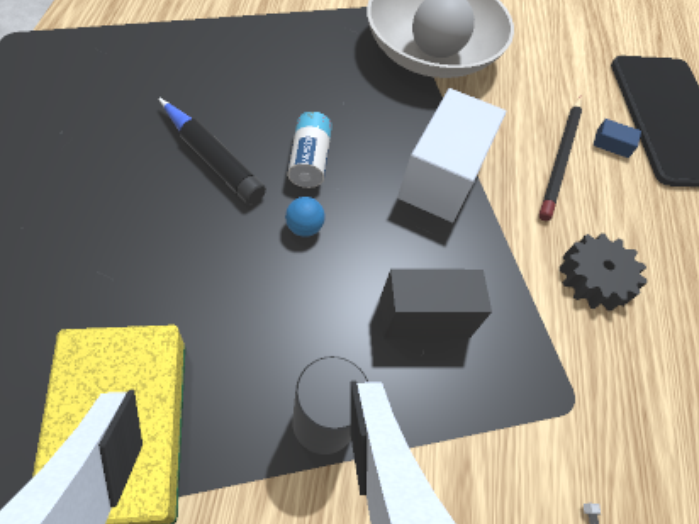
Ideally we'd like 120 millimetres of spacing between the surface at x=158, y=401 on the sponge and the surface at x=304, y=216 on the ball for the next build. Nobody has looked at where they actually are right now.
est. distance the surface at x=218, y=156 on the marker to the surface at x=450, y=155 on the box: 157 millimetres.
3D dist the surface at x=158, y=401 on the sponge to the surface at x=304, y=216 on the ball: 143 millimetres.
